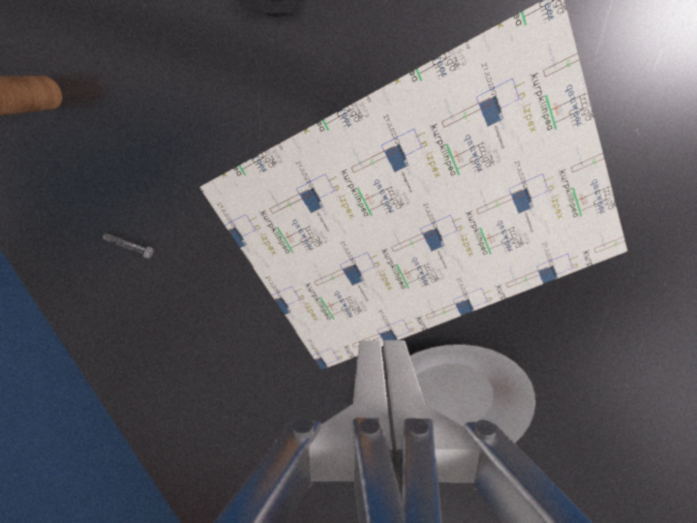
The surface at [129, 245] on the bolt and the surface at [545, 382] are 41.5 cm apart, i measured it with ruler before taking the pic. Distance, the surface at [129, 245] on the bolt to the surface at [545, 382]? 41.5 cm.
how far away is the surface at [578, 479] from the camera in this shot About 46.6 cm.
